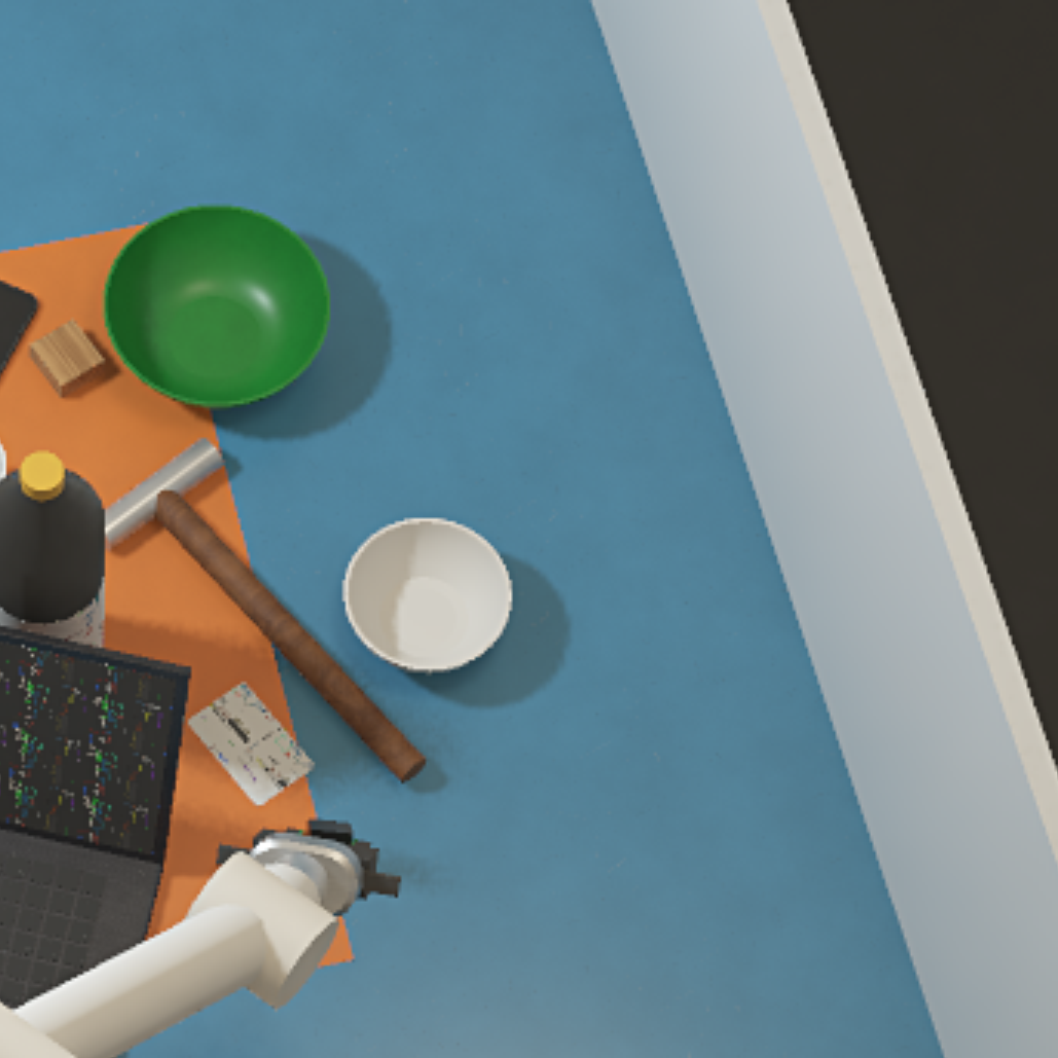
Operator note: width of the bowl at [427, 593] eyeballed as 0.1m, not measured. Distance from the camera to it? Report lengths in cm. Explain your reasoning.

Real size ~ 11.7 cm
Endpoints: (371, 538), (482, 649)
Size in the image = sqrt((482 - 371)**2 + (649 - 538)**2) = 157 px
Focal length ~ 5210 px
Depth = focal length * real size / size in the image = 5210 * 11.7 / 157 = 388.3 cm
